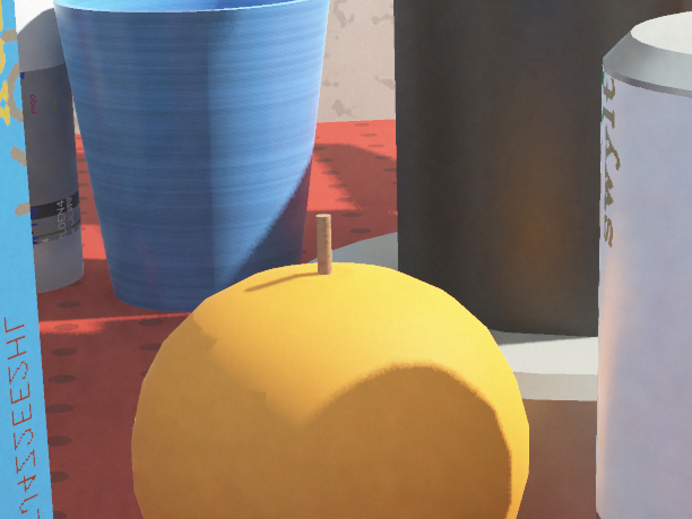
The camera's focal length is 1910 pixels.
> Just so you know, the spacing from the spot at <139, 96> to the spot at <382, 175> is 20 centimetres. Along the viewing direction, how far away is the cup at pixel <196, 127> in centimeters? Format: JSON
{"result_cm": 50.6}
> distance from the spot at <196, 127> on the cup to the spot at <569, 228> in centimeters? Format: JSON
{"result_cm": 15.8}
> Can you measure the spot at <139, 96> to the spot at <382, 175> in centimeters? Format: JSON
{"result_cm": 20}
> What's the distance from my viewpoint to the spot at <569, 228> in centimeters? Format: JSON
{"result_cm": 37.6}
